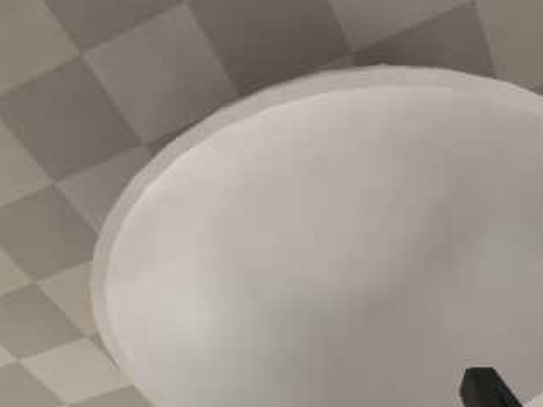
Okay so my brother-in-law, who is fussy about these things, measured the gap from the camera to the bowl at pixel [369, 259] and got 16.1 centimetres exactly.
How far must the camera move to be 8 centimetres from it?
That would be 8.1 centimetres.
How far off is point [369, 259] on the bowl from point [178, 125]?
It comes to 5.5 centimetres.
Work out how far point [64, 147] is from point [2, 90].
It comes to 1.7 centimetres.
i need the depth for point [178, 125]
That's 14 centimetres.
